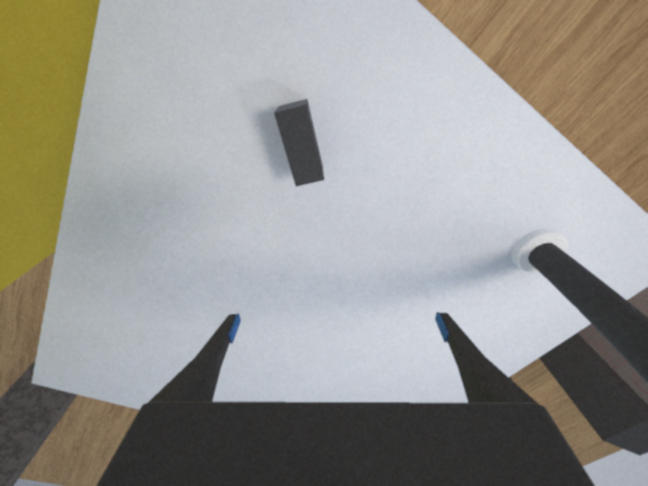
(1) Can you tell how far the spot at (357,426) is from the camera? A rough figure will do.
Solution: 3 inches.
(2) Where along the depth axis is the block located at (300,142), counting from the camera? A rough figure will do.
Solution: 15 inches.
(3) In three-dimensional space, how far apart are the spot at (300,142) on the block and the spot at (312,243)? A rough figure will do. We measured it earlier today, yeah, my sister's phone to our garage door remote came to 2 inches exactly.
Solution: 8 inches.
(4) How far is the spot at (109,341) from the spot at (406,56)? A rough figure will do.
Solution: 31 inches.
